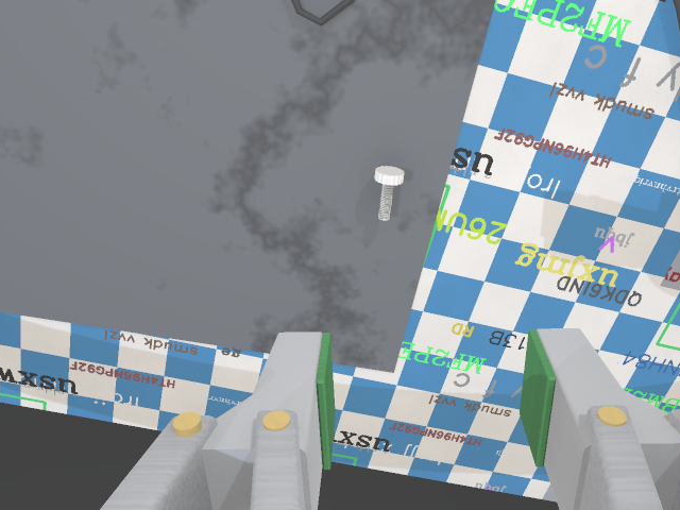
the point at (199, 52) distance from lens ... 284 millimeters
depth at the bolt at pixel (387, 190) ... 301 millimeters
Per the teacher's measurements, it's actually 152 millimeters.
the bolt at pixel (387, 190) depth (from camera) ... 152 millimeters
